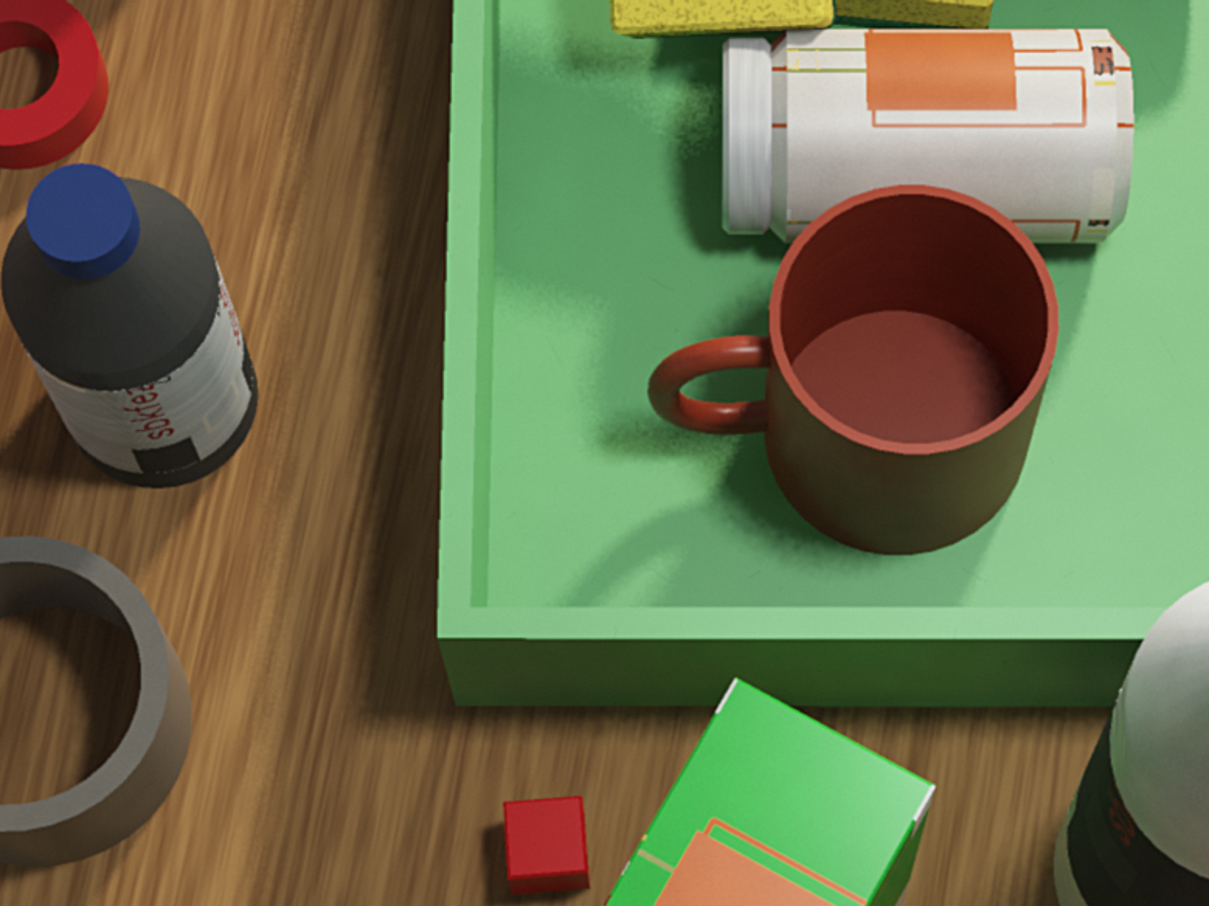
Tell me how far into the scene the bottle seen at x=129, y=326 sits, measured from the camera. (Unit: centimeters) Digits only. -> 95.5
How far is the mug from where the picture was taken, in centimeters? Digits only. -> 106.4
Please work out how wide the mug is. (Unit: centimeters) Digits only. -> 9.7
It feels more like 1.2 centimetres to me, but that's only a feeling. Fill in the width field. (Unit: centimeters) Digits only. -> 9.7
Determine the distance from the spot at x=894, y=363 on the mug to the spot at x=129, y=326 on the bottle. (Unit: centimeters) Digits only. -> 25.3
